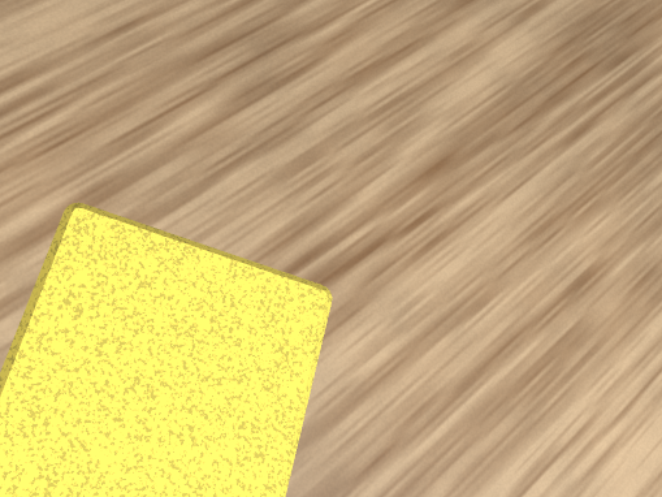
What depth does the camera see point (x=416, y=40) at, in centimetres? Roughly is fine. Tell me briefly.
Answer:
Point (x=416, y=40) sits 26 cm from the camera.
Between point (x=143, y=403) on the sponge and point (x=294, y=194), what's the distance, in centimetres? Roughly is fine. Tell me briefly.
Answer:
Straight-line distance, point (x=143, y=403) on the sponge to point (x=294, y=194): 8 cm.
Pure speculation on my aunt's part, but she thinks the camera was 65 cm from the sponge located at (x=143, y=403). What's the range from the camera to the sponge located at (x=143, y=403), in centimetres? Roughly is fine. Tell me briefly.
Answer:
The range from the camera to the sponge located at (x=143, y=403) is 17 cm.
